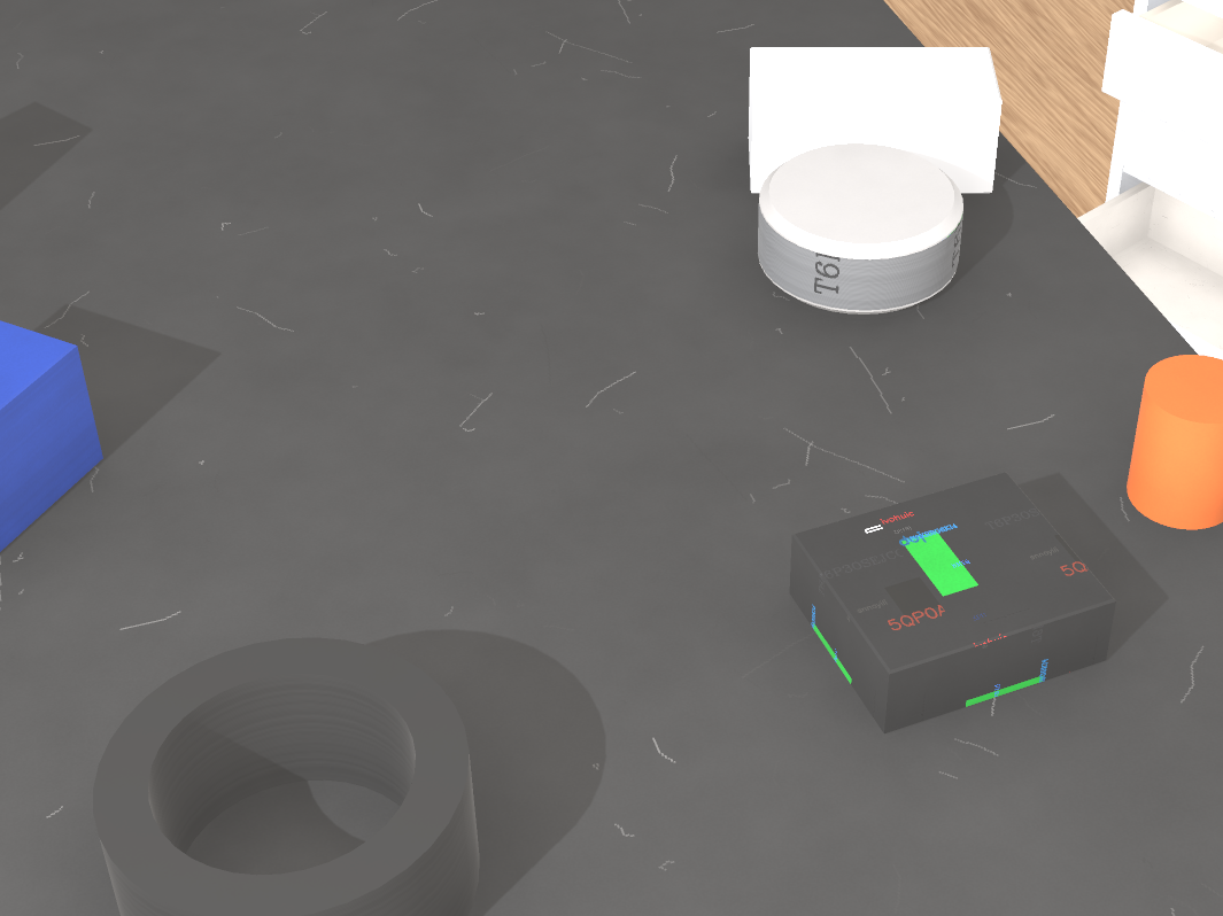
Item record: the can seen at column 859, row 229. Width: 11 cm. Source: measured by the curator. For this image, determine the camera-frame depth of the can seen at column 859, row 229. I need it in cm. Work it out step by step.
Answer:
Physical size ≈ 11.0 cm (from the question)
Opposite edges: (758, 229), (961, 229)
Apparent size = 961 - 758 = 203 px
Focal length ≈ 2070 px
Depth = focal length · physical size / apparent size = 2070 · 11.0 / 203 = 112.2 cm
